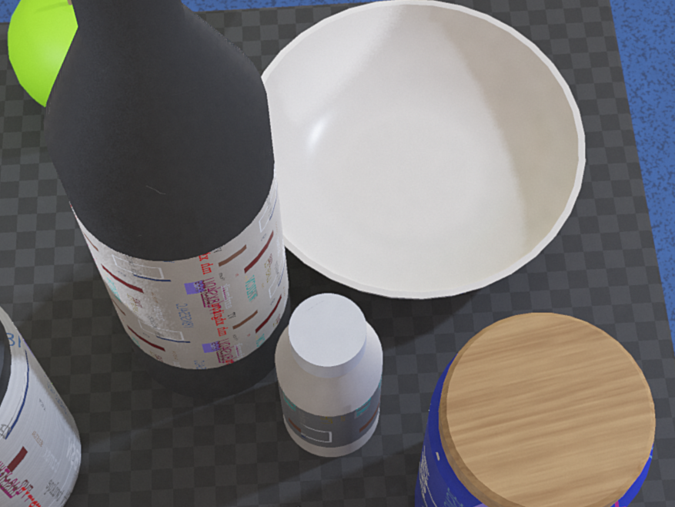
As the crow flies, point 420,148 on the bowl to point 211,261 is 20.5cm.
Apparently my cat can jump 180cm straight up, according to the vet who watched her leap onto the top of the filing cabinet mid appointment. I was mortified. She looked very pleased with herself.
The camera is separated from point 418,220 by 61.5cm.
